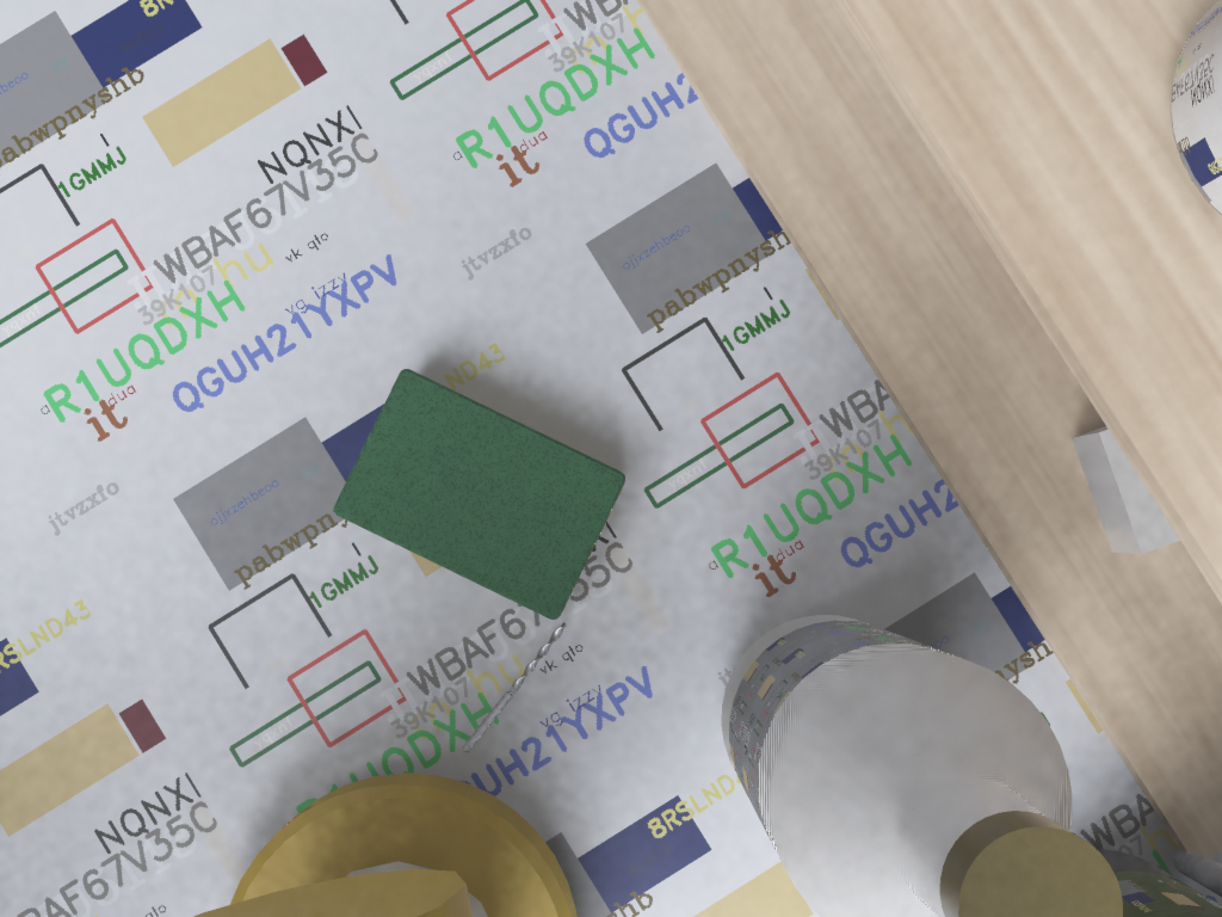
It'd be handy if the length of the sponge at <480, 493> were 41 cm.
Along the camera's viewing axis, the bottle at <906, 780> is 36.8 cm out.
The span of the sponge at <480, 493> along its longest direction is 8.7 cm.
